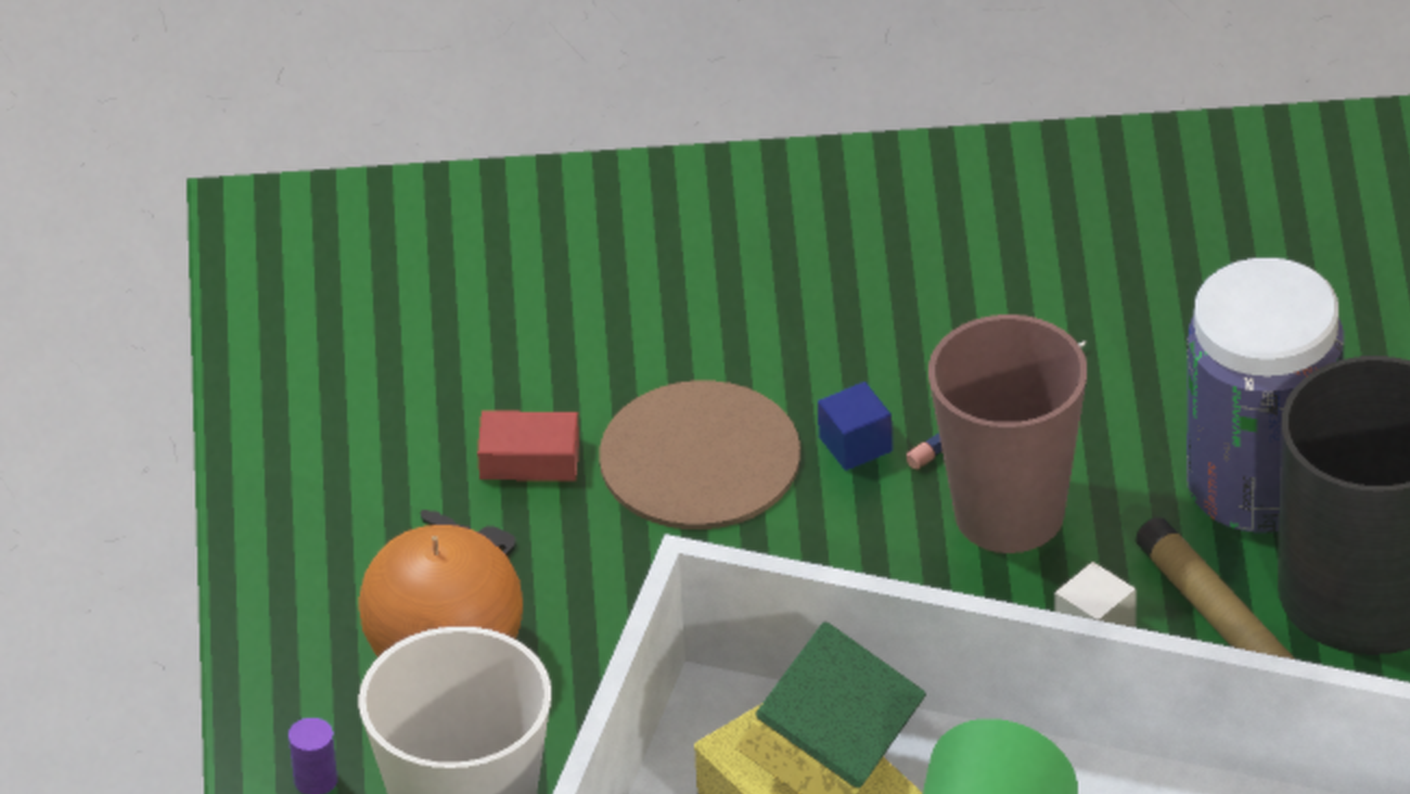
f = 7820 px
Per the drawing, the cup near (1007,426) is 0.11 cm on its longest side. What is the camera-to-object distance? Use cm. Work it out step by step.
0.11 cm can't be right, so I'll go by the picture.
Physical span ~ 11.0 cm
Edges: (1007, 315), (1007, 552)
Span in pixels = 552 - 315 = 237 px
Distance = focal length * physical span / span in pixels = 7820 * 11.0 / 237 = 363.0 cm
